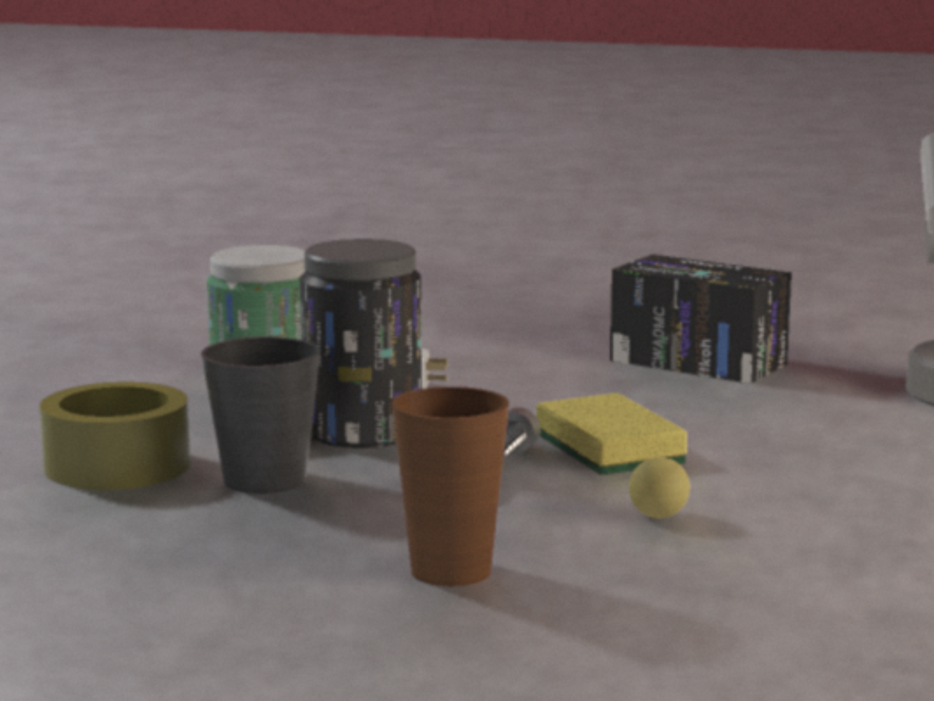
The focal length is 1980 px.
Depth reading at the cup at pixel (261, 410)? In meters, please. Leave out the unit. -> 1.32
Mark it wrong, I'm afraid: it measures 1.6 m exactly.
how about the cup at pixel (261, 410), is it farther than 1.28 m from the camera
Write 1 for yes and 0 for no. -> 1
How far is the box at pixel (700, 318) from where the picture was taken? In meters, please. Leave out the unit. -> 1.96
